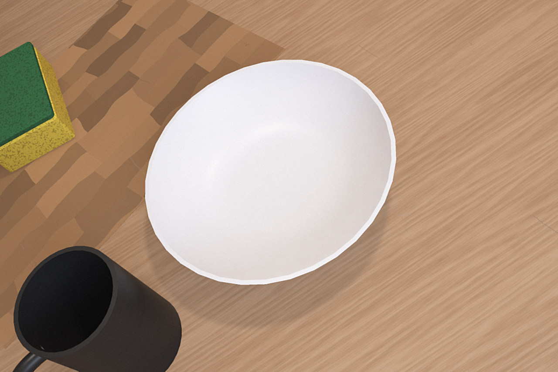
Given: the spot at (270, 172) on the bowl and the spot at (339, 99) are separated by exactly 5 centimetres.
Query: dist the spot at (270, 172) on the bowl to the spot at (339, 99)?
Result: 5 centimetres
